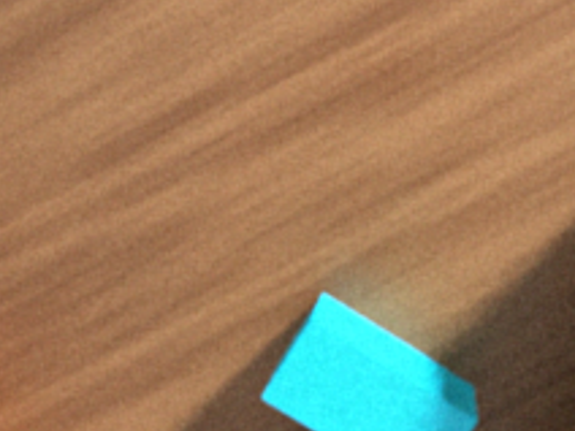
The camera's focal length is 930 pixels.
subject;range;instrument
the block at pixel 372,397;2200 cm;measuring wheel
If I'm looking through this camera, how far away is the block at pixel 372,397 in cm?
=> 2200 cm can't be right. It looks like about 22.6 cm.
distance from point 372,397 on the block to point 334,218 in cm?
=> Estimated: 4.6 cm.
